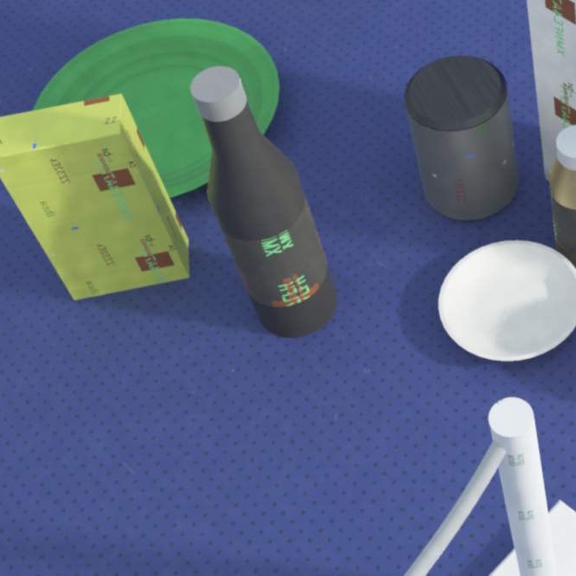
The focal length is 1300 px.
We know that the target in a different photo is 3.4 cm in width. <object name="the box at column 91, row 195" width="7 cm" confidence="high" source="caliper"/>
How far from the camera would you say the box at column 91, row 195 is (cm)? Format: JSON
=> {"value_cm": 66.5}
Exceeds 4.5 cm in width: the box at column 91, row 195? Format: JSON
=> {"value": true}
